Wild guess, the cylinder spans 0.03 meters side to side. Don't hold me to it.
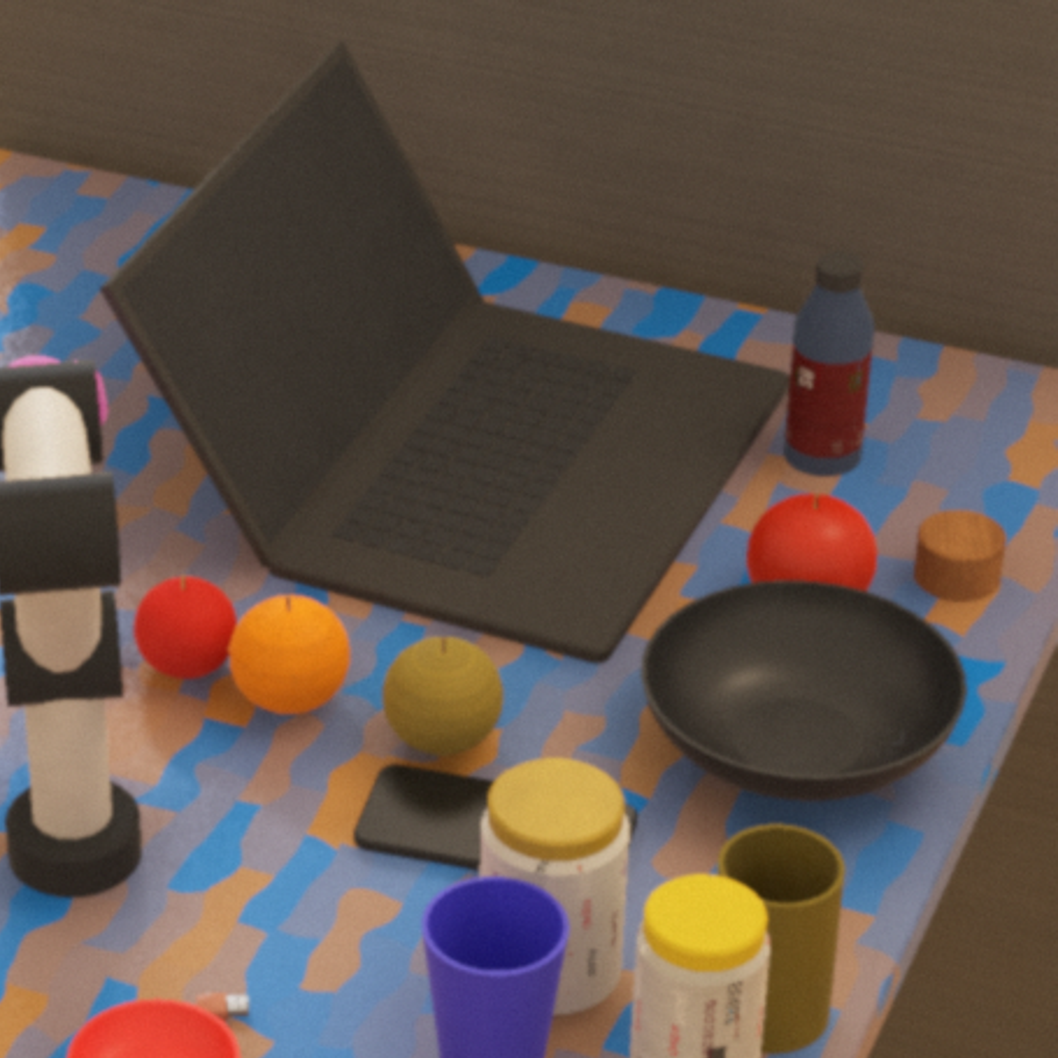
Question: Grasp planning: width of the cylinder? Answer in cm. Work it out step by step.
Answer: Distance from the camera ≈ 226.0 cm
Opposite edges: (918, 550), (1003, 561)
Span in the image = √((1003 − 918)² + (561 − 550)²) = 86 px
Focal length ≈ 3560 px
True span = distance from the camera × span in the image / focal length = 226.0 × 86 / 3560 = 5.5 cm
